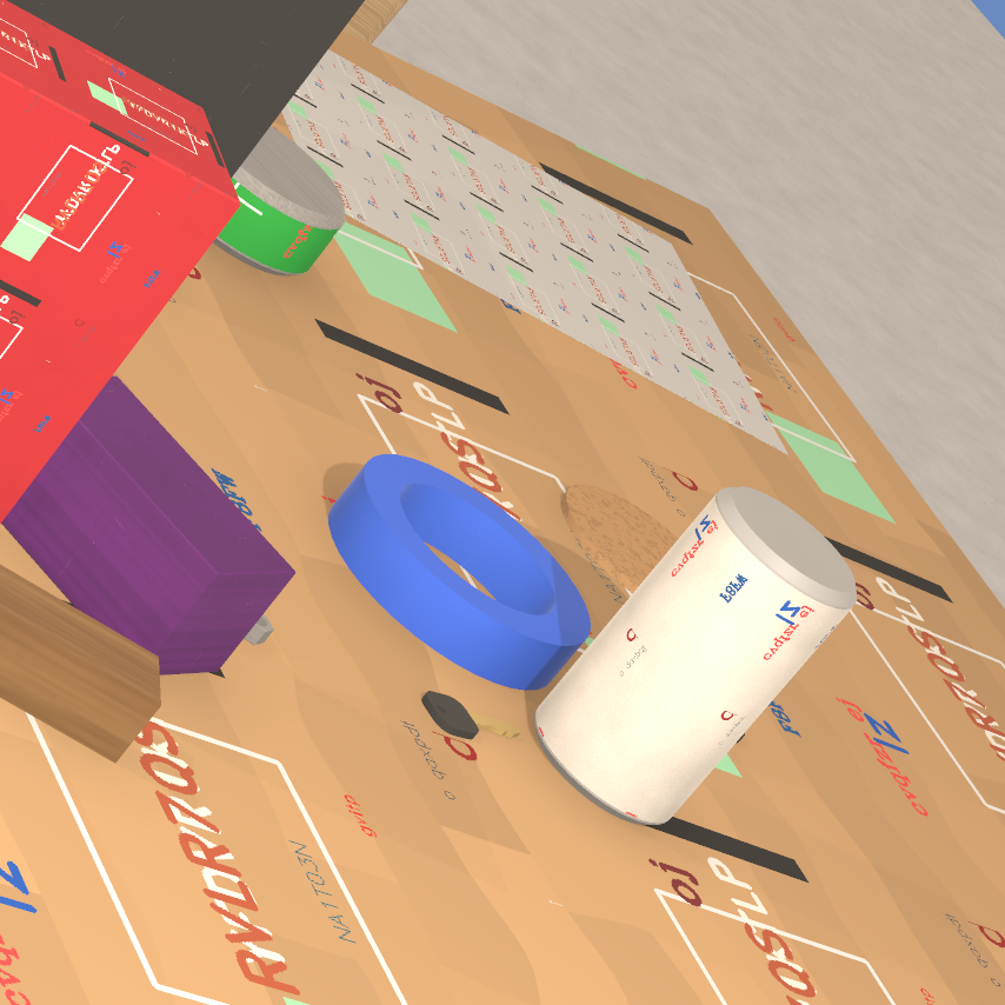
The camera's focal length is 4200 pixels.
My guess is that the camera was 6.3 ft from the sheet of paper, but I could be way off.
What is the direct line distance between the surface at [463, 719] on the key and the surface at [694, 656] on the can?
0.3 ft
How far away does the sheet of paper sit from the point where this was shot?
6.9 ft
